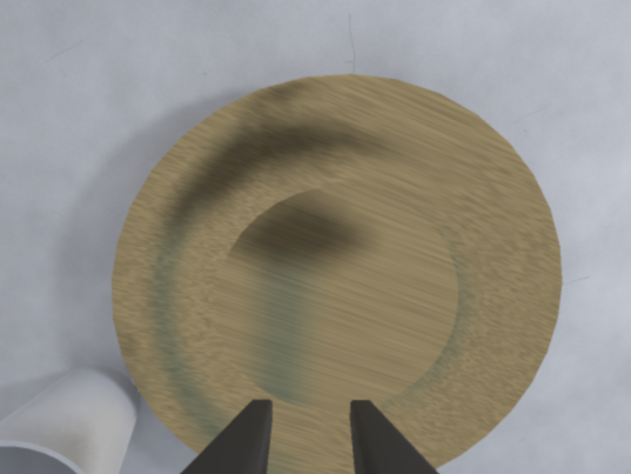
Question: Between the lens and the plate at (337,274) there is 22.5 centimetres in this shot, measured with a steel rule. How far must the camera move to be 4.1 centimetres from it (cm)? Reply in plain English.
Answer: That comes to 18.4 centimetres.

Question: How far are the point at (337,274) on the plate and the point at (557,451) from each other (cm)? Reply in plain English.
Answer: Straight line: 20.1 centimetres.

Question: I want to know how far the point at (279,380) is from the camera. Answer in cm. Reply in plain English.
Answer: Depth: 23.9 centimetres.

